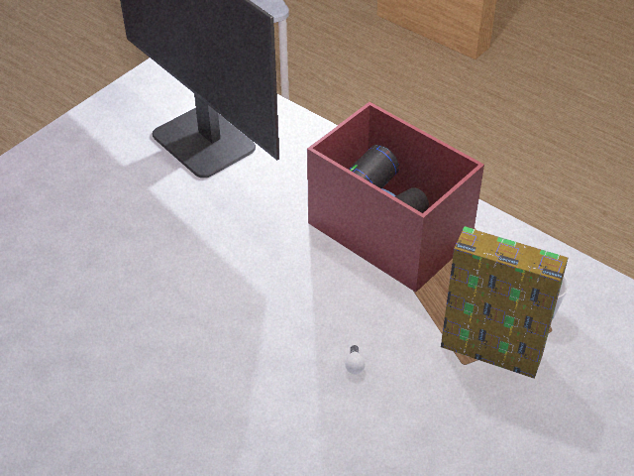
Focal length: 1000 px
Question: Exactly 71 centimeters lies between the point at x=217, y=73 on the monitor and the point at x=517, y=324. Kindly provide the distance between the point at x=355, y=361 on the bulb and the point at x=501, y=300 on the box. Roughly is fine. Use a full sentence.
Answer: The vector from the point at x=355, y=361 on the bulb to the point at x=501, y=300 on the box has a length of 26 centimeters.

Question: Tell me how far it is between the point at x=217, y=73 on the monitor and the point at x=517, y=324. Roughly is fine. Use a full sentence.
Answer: The distance from the point at x=217, y=73 on the monitor to the point at x=517, y=324 is 71 centimeters.

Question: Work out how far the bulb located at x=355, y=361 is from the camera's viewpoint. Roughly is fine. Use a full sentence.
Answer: Measured from the camera, the bulb located at x=355, y=361 is 160 centimeters away.

